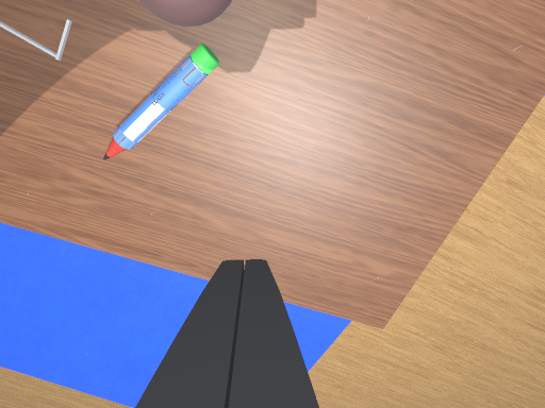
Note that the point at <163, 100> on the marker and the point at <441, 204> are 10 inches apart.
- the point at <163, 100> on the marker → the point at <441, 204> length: 10 inches
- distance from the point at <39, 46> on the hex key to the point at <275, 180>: 8 inches
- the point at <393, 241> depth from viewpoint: 13 inches
